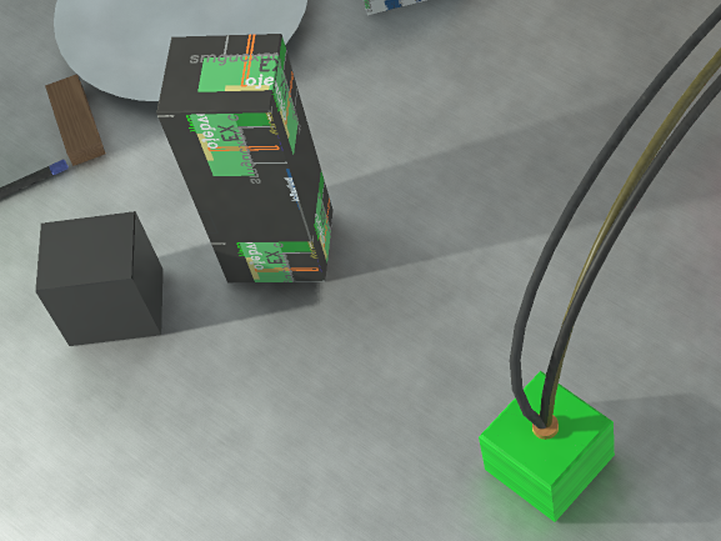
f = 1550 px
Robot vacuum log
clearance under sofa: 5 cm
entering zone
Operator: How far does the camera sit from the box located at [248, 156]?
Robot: 101.2 cm
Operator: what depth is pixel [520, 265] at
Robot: 111.6 cm
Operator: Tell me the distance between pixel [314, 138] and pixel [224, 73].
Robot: 22.5 cm
